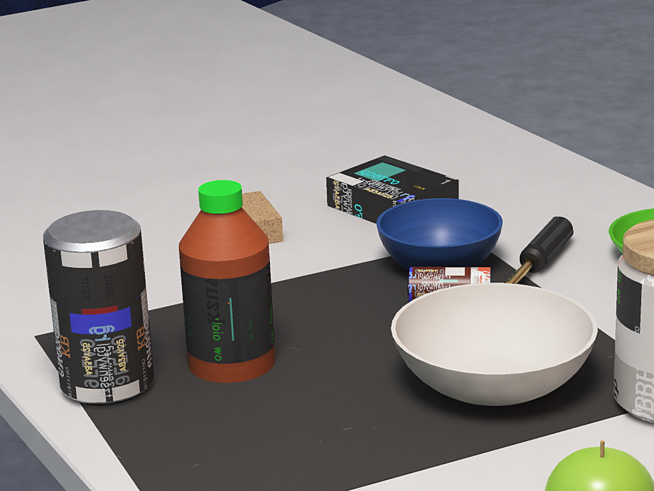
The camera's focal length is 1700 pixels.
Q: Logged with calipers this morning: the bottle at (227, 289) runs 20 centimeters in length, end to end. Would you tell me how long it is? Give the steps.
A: Actual size = 20.0 cm (from the question)
There's nothing to calculate: the length is 20.0 cm.
